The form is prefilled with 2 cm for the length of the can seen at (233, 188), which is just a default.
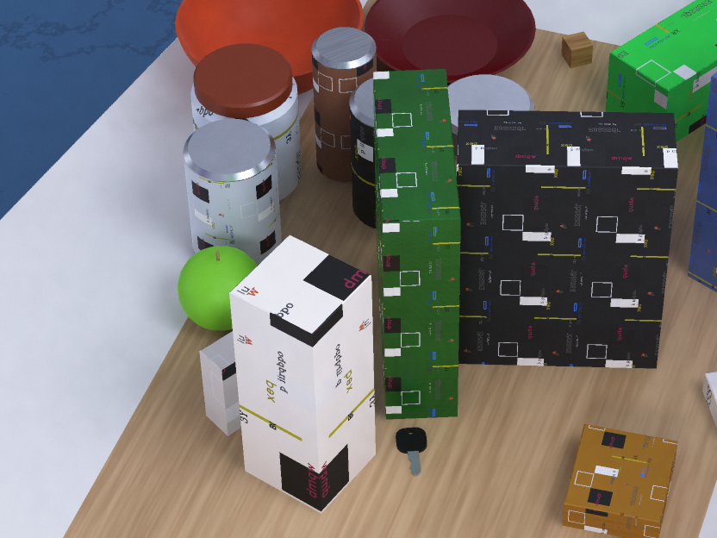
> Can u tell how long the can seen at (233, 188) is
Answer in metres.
0.1 m.
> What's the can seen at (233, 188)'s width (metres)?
0.07 m.
